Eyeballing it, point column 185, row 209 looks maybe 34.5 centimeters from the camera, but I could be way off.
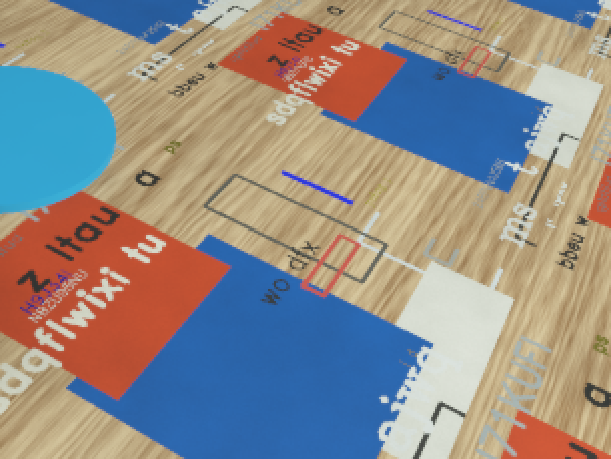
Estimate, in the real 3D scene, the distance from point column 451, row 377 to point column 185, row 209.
approx. 11.1 centimeters
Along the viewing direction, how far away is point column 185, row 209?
approx. 26.9 centimeters
